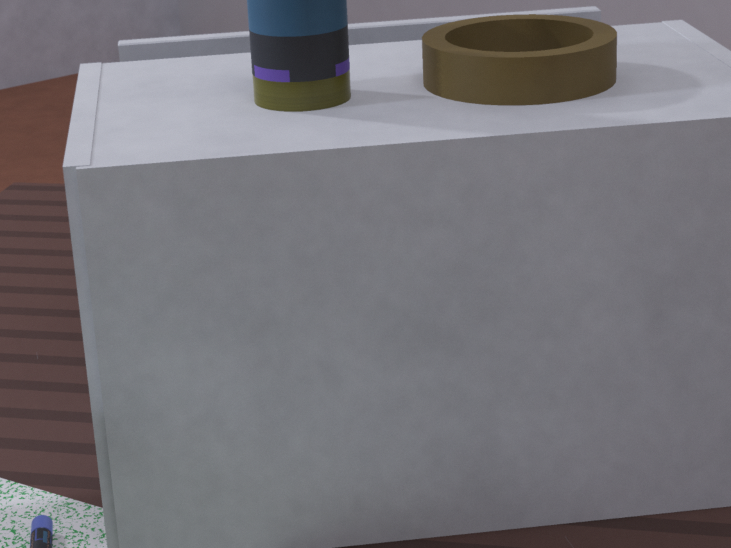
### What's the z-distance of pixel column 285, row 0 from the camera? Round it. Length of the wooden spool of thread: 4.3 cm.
76 cm

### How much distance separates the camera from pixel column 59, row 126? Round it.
401 cm

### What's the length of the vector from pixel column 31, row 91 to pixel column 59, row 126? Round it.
41 cm

